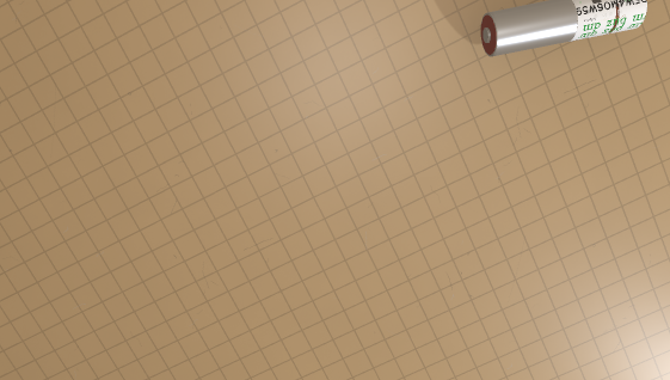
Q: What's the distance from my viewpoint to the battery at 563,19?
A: about 28 centimetres
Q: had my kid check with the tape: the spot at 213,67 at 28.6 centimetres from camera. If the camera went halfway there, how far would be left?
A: 14.3 centimetres
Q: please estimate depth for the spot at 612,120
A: about 31.5 centimetres
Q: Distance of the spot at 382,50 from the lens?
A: about 29.4 centimetres
